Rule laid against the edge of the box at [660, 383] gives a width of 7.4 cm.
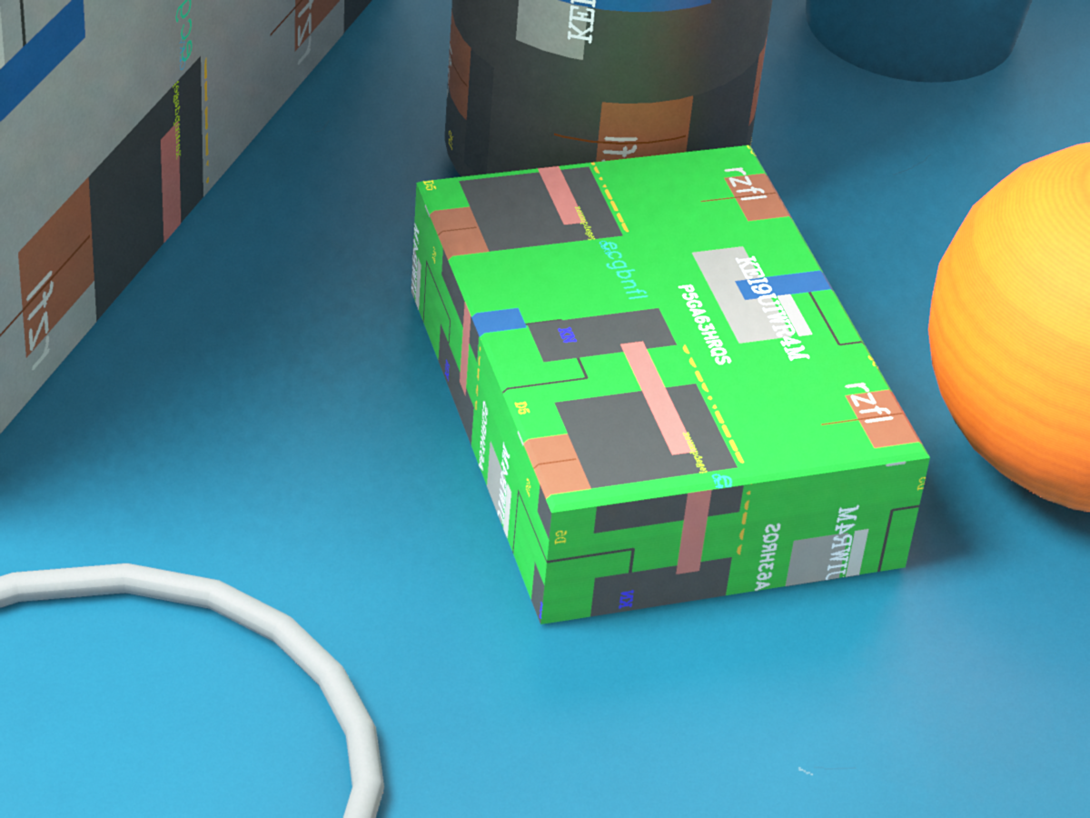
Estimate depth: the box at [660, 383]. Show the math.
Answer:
True span = 7.4 cm (as stated)
Edges: (456, 406), (863, 343)
Span in the image = sqrt((863 - 456)^2 + (406 - 343)^2) = 412 px
Focal length: about 2600 px
Distance = focal length * true span / span in the image = 2600 * 7.4 / 412 = 46.7 cm
